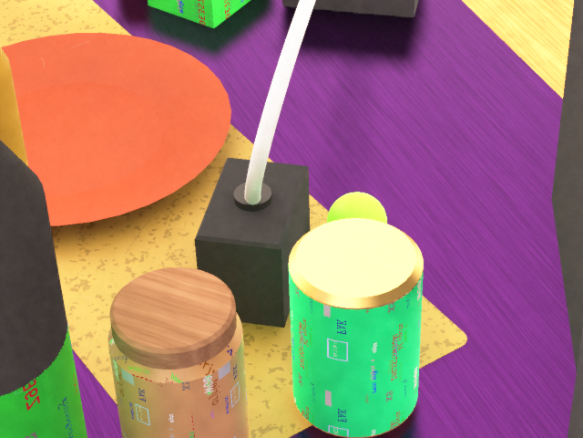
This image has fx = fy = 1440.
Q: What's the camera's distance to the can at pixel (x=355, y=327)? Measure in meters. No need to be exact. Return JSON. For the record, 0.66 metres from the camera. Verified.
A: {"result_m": 0.66}
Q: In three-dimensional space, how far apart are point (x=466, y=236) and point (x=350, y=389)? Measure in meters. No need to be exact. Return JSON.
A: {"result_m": 0.18}
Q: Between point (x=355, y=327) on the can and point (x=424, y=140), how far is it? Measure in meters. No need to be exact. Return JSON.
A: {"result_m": 0.27}
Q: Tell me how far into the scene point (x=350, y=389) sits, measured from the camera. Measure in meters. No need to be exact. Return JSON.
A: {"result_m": 0.69}
